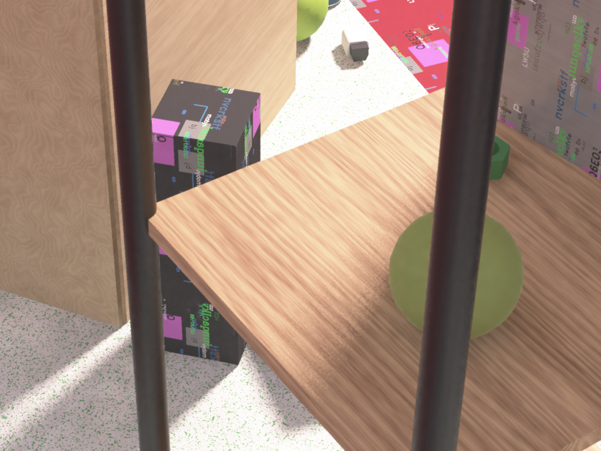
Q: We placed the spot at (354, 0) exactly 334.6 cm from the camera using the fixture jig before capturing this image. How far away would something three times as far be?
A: Going by the figure you gave, it's 1003.8 cm.
